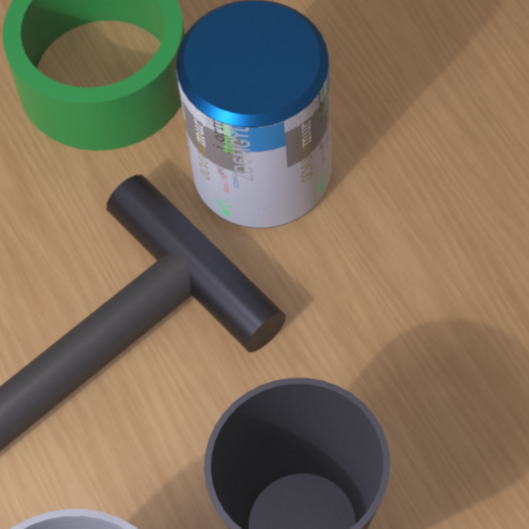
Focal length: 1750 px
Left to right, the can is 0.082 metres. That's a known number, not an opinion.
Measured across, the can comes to 0.082 metres.
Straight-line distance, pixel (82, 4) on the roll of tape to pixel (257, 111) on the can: 0.217 metres.
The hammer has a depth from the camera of 0.991 metres.
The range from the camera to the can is 0.953 metres.
